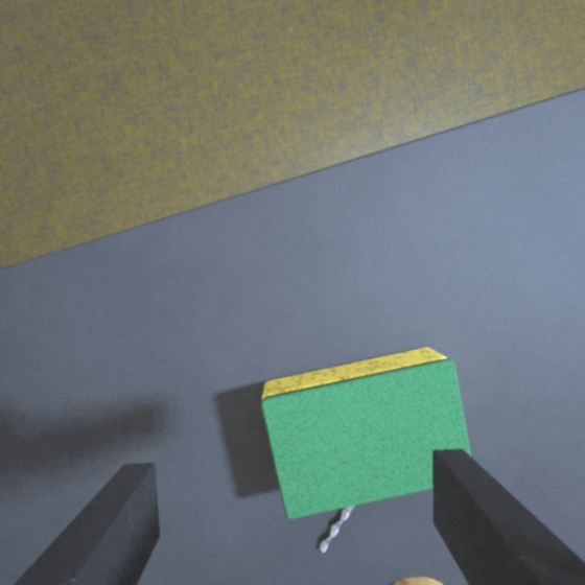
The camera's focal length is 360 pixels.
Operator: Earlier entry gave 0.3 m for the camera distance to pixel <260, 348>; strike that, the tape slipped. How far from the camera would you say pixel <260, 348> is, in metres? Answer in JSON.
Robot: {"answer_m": 0.224}
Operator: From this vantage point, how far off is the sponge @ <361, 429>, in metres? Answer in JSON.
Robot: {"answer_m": 0.195}
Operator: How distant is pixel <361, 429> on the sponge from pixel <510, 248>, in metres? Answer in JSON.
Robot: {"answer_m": 0.146}
